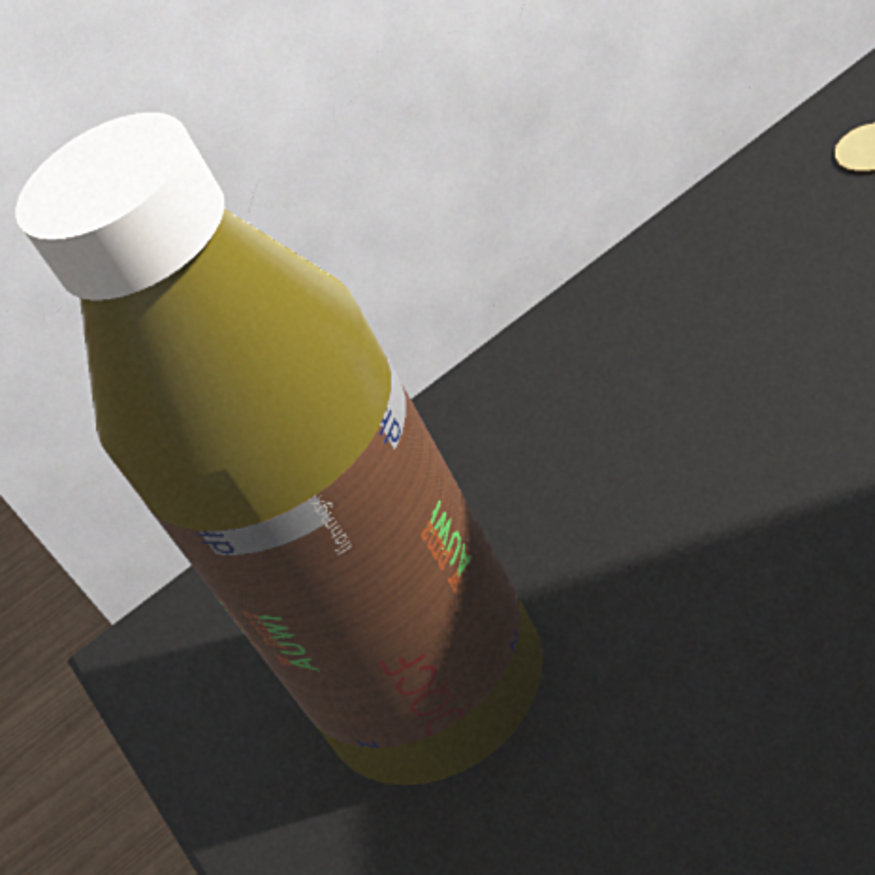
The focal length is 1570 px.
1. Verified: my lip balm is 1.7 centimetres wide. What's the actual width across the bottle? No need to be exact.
5 centimetres.
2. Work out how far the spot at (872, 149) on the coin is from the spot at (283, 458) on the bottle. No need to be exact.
22 centimetres.
